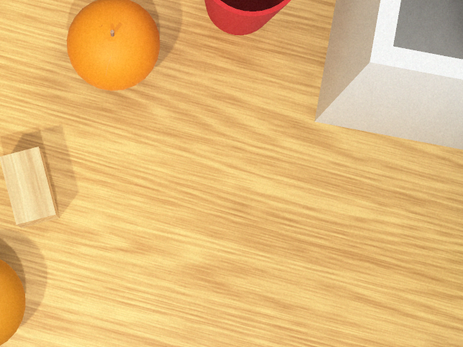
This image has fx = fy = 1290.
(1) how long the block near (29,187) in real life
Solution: 4.9 centimetres
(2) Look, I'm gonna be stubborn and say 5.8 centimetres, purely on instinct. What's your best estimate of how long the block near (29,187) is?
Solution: 4.9 centimetres
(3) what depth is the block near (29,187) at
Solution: 86.2 centimetres
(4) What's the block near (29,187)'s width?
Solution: 2.9 centimetres
